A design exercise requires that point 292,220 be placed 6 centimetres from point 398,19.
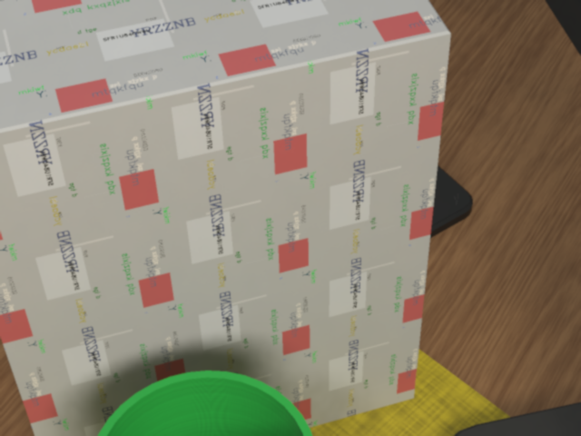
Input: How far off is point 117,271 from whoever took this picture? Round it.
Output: ~40 centimetres
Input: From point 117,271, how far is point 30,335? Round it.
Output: ~4 centimetres
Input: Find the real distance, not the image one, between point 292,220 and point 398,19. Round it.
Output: ~8 centimetres
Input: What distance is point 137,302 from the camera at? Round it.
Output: ~41 centimetres
